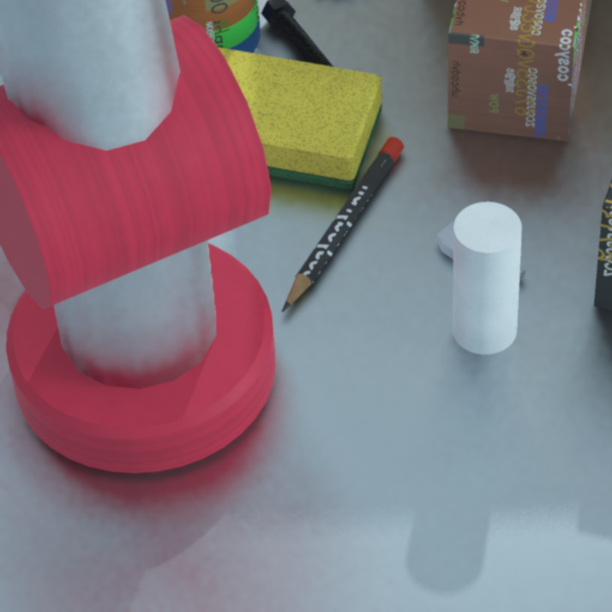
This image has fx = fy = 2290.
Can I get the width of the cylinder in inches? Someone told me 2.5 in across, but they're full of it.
1.2 in.
